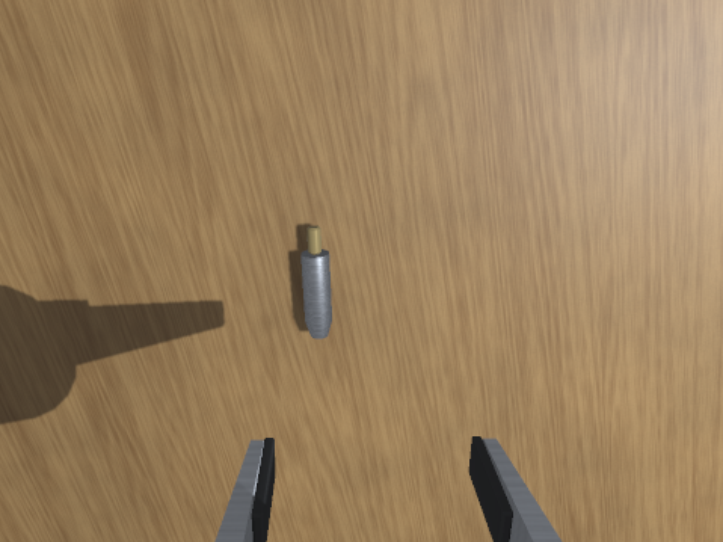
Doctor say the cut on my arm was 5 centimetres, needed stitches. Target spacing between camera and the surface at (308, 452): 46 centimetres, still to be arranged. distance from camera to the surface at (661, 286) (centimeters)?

About 23.5 centimetres

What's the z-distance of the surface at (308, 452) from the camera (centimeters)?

About 26 centimetres

